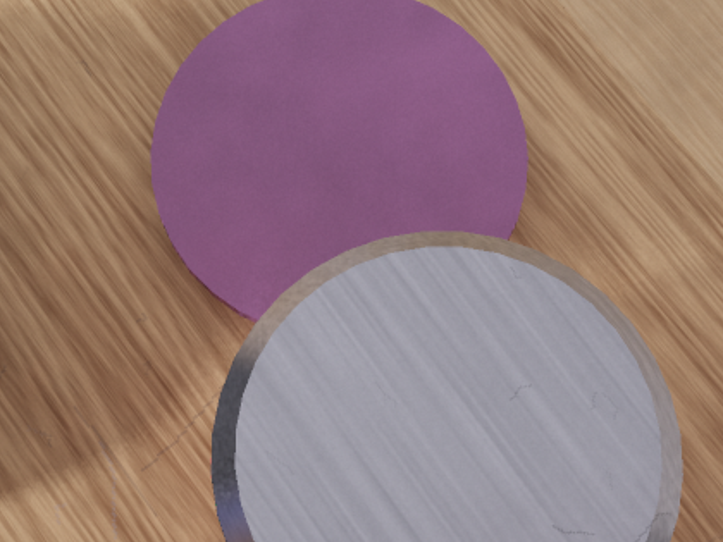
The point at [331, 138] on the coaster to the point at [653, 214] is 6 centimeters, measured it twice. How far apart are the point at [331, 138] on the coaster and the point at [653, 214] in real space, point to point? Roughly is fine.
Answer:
6 centimeters
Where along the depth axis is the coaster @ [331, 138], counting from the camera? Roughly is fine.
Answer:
30 centimeters
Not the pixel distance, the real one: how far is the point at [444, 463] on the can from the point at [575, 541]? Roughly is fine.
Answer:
2 centimeters
